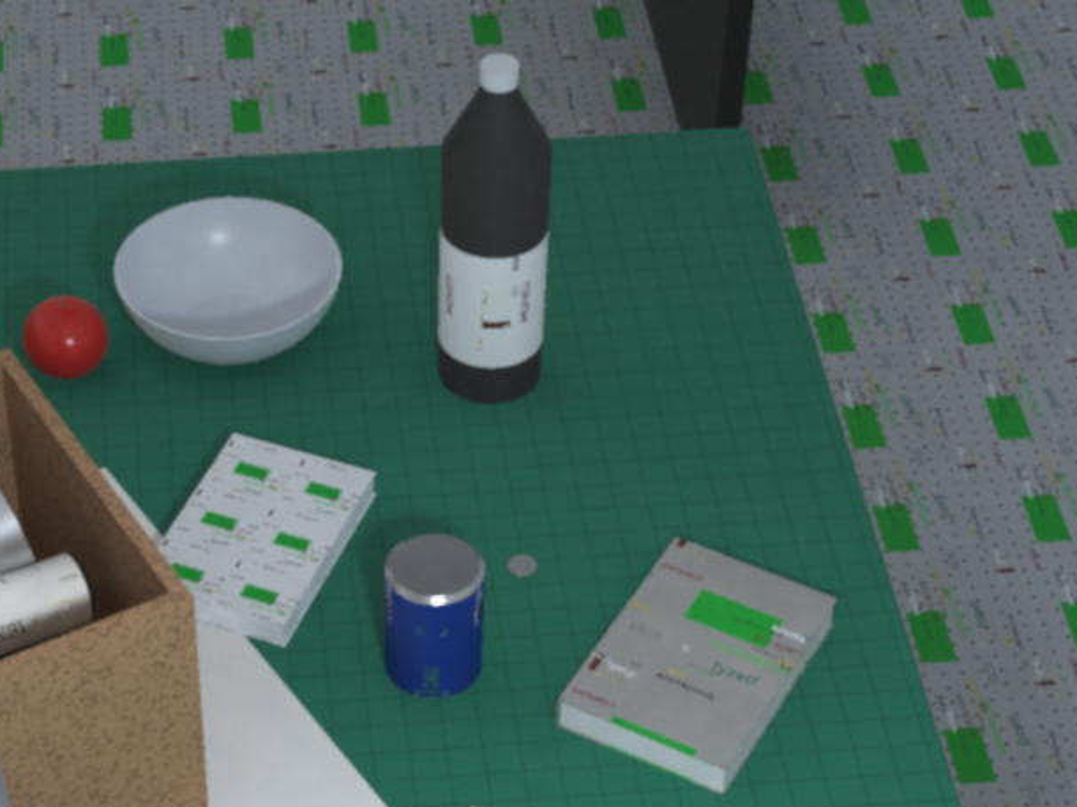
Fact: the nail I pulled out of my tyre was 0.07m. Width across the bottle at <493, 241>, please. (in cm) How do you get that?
Distance: about 224.1 cm
Opposite edges: (439, 227), (545, 230)
Apparent size = sqrt((545 - 439)^2 + (230 - 227)^2) = 106 px
Focal length: about 2790 px
True size = distance * apparent size / focal length = 224.1 * 106 / 2790 = 8.5 cm
